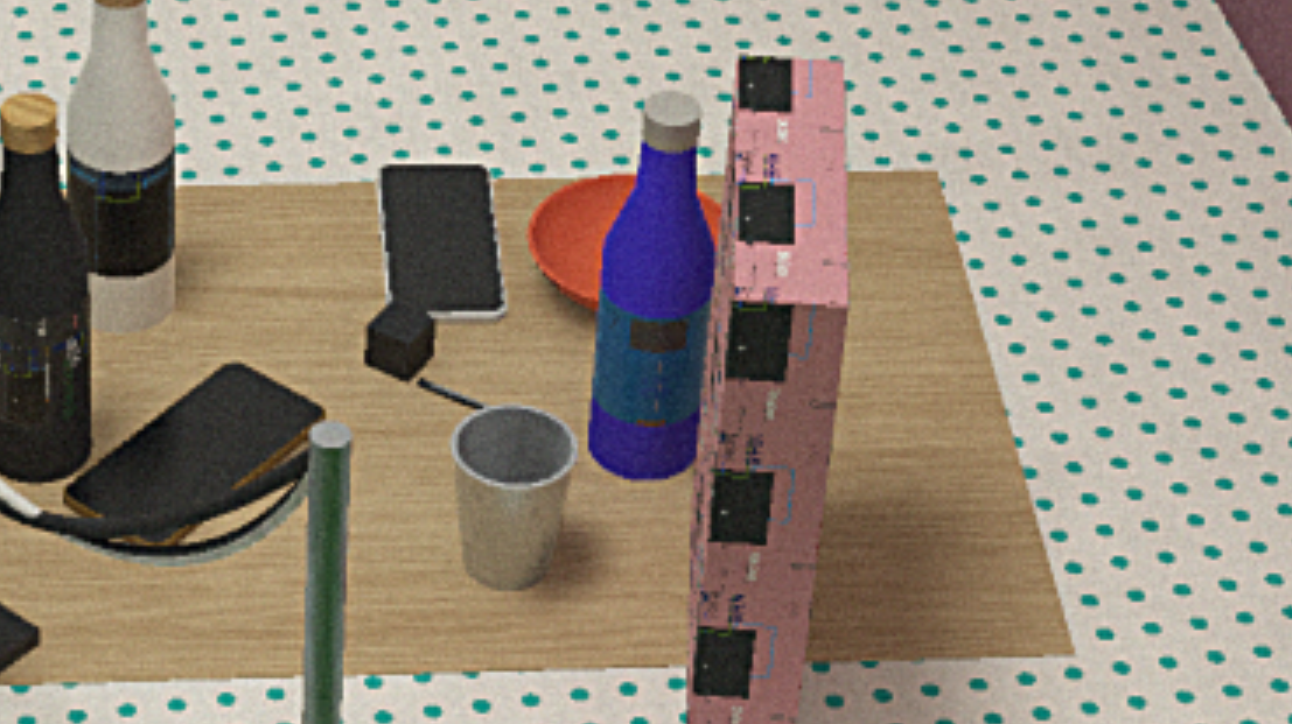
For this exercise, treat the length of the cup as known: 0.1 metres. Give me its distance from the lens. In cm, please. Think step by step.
Real span ≈ 10.0 cm, as given
Edge pixels: (514, 407), (514, 589)
Span in the image = 589 − 407 = 182 px
Focal length ≈ 4360 px
Depth = focal length × real span ÷ span in the image = 4360 × 10.0 ÷ 182 = 239.6 cm
